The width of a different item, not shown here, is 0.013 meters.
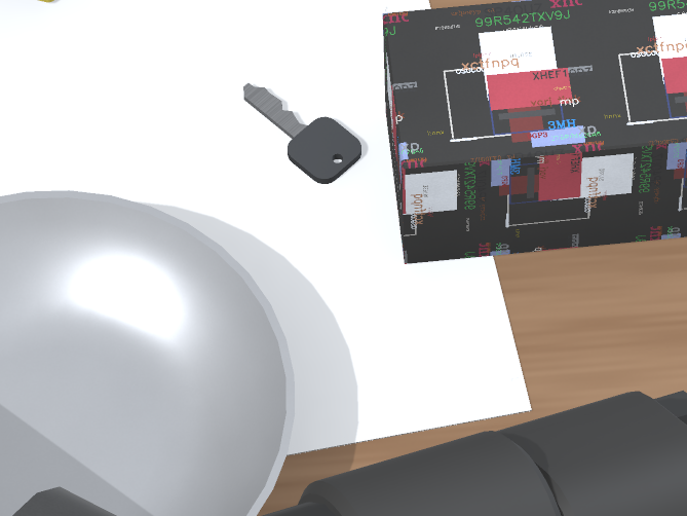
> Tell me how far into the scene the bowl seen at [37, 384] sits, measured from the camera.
1.45 meters.
